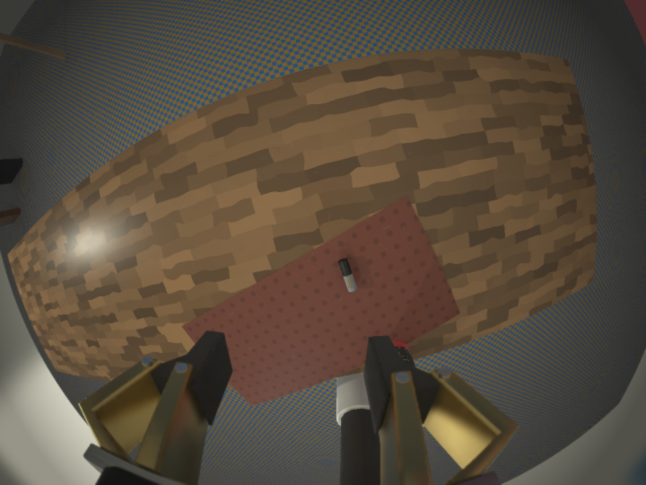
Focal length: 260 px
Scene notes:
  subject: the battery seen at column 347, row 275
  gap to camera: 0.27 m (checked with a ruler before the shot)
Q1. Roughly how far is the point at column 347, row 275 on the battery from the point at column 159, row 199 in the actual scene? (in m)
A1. 0.245 m

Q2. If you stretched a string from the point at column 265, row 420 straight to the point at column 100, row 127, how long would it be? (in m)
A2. 1.731 m

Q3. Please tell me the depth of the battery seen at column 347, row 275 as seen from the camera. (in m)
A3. 0.27 m

